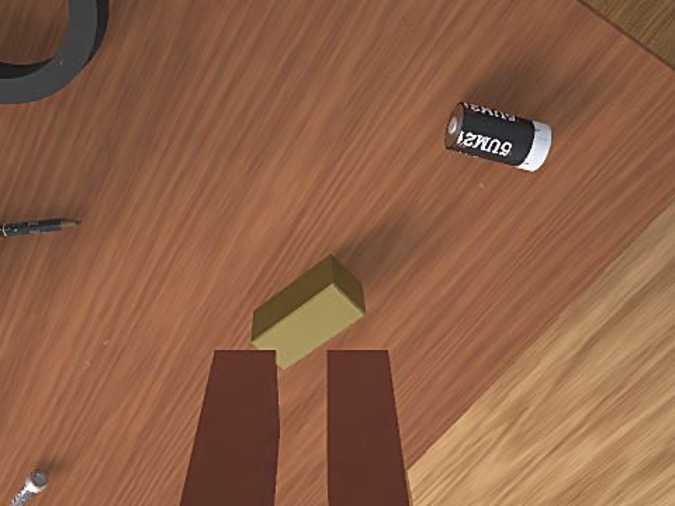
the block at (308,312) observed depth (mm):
386
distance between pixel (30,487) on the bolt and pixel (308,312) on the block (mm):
275
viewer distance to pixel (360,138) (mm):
365
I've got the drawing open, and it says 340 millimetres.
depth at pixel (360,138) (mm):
340
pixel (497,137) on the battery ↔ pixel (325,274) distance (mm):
118
